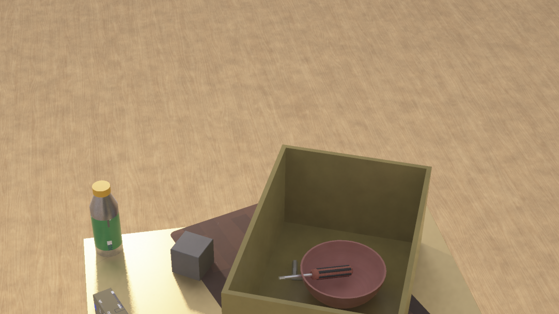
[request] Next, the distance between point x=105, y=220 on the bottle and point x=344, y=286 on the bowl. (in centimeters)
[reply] About 42 centimeters.
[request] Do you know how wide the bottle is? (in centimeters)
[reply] About 5 centimeters.
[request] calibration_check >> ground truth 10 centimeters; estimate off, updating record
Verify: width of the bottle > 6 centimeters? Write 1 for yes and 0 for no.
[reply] 1
